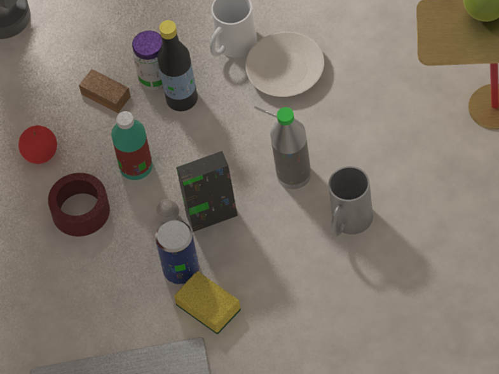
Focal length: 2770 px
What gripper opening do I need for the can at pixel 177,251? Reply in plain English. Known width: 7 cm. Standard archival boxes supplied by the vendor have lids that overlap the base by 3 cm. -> I'll go with the given 7 cm.
